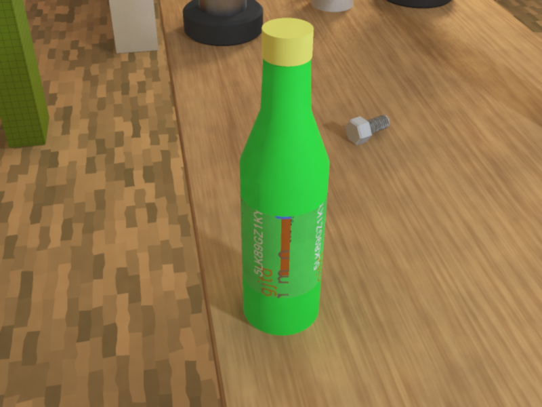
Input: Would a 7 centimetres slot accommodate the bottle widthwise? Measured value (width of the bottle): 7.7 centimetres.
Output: no
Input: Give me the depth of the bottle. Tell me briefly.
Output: 56 centimetres from the camera.
